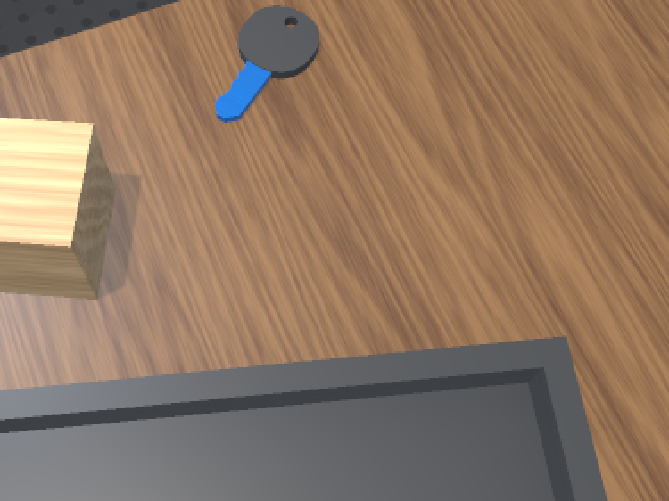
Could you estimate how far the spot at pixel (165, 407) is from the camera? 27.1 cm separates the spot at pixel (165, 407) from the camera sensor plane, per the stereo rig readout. That's given as 27.1 cm.
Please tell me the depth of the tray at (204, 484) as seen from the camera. It's 27.5 cm away.
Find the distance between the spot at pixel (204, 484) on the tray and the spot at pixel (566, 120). 20.2 cm
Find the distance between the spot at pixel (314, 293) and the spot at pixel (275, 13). Straight line: 12.6 cm.
